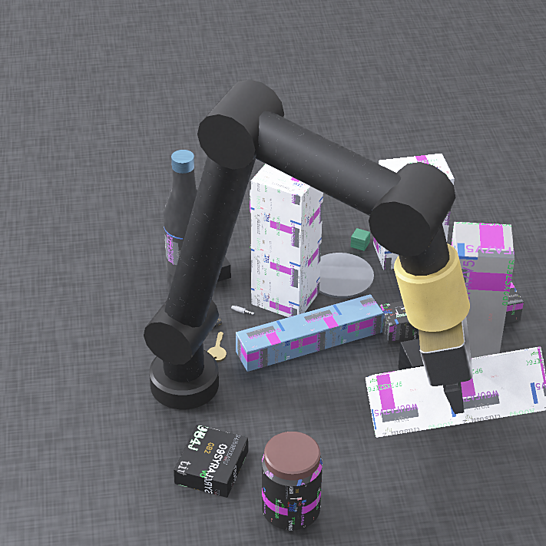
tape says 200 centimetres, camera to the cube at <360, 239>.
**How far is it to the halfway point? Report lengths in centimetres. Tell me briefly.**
That would be 100 centimetres.

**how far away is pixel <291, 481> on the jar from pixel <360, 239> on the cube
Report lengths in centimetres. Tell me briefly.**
Between pixel <360, 239> on the cube and pixel <291, 481> on the jar, the distance is 54 centimetres.

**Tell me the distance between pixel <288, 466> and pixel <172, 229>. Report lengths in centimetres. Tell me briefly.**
Measured point to point, pixel <288, 466> and pixel <172, 229> are 44 centimetres apart.

